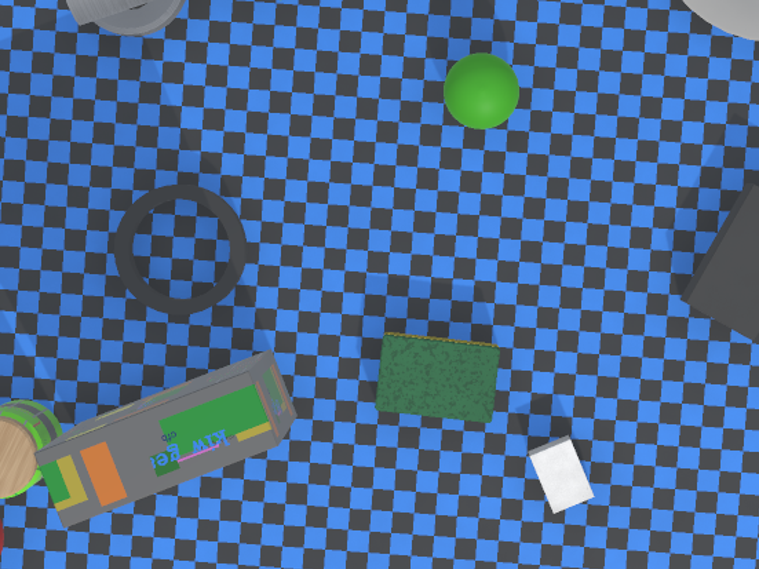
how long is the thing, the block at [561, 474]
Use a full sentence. The span of the block at [561, 474] along its longest direction is 0.05 meters.
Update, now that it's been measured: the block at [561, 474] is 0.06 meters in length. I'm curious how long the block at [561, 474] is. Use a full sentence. The overall length of the block at [561, 474] works out to 0.06 meters.
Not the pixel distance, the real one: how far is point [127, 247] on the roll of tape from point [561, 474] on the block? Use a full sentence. The segment joining point [127, 247] on the roll of tape and point [561, 474] on the block has a length of 0.44 meters.
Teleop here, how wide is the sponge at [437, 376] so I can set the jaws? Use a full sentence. The physical width of the sponge at [437, 376] comes out to 0.07 meters.
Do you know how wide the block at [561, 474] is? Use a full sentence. Edge to edge, the block at [561, 474] spans 0.04 meters.
